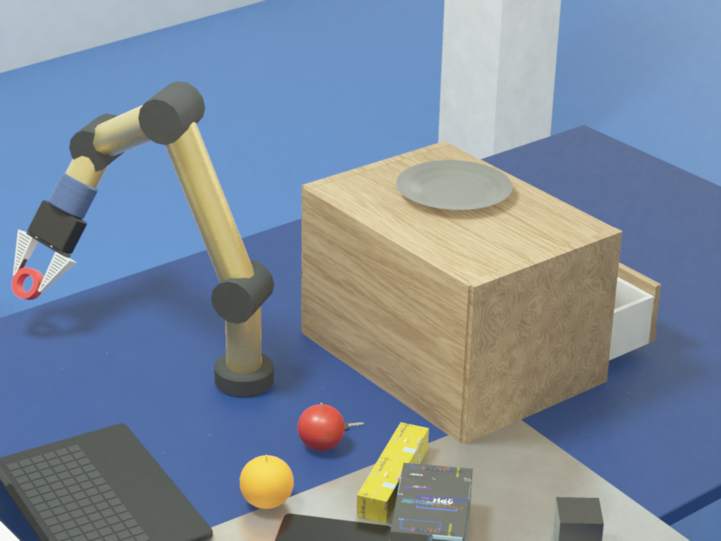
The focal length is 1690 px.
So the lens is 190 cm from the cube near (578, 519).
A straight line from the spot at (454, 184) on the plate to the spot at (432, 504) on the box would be 51 cm long.
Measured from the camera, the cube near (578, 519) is 190 cm away.
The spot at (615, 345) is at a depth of 227 cm.
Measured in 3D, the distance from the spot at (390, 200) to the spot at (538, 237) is 21 cm.
